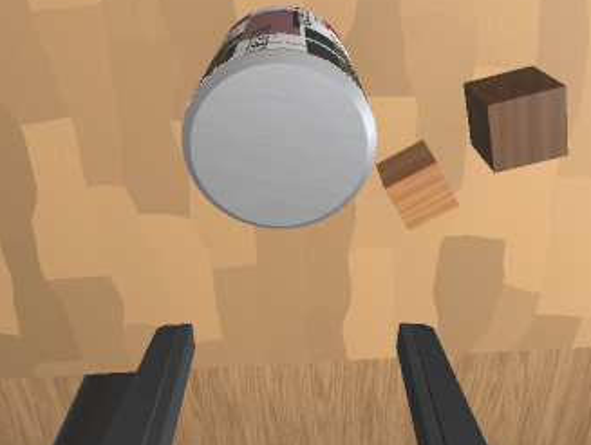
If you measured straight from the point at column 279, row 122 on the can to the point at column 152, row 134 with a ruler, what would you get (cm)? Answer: 14.4 centimeters
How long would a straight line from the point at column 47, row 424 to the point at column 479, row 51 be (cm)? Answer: 162.7 centimeters
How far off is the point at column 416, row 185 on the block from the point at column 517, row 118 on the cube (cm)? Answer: 6.4 centimeters
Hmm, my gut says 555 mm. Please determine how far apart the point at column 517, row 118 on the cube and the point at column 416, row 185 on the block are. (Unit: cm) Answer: 6.4 centimeters
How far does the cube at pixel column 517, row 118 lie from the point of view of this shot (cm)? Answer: 25.3 centimeters
